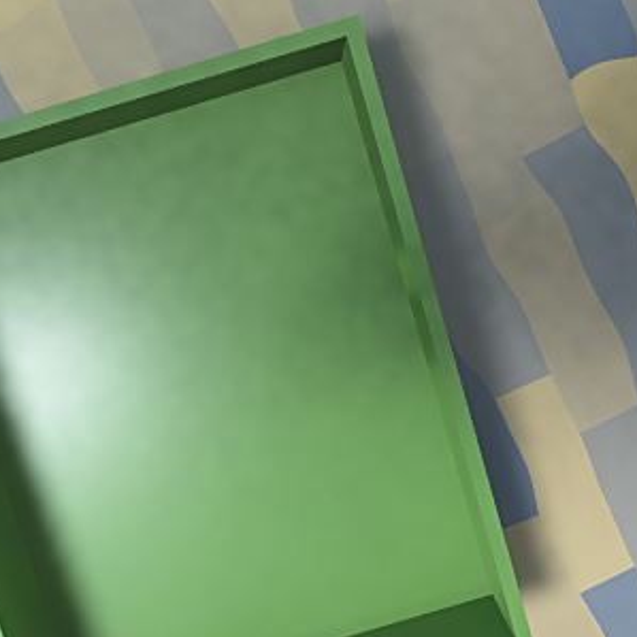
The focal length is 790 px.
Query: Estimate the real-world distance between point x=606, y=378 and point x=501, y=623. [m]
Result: 0.087 meters
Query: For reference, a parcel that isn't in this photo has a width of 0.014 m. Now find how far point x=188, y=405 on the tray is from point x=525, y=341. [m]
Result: 0.114 meters
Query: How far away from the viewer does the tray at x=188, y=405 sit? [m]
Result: 0.262 meters
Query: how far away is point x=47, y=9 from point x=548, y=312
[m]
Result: 0.189 meters
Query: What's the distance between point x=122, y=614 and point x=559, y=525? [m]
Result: 0.152 meters
